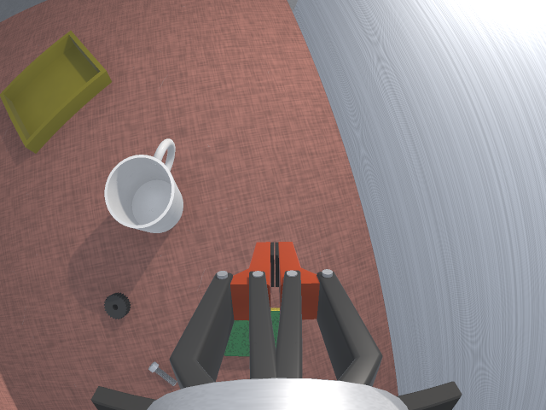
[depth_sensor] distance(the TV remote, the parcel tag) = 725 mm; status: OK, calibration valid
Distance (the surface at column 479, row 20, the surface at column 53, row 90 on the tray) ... 645 mm
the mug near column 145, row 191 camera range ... 343 mm
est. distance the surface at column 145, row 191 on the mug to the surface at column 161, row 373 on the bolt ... 251 mm
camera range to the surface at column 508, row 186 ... 267 mm
